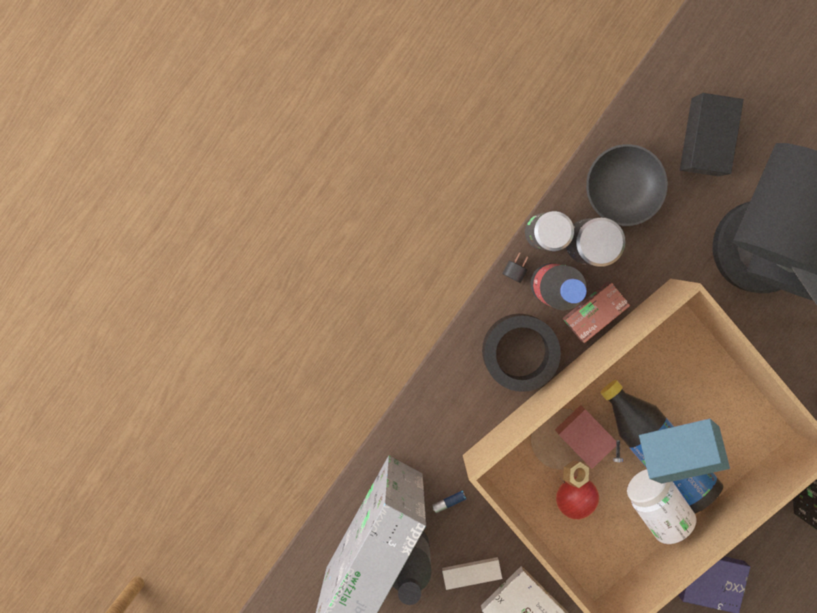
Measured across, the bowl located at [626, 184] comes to 0.4ft.
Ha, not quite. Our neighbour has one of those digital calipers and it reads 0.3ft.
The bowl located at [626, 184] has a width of 0.3ft.
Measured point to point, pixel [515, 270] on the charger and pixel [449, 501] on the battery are 0.9ft apart.
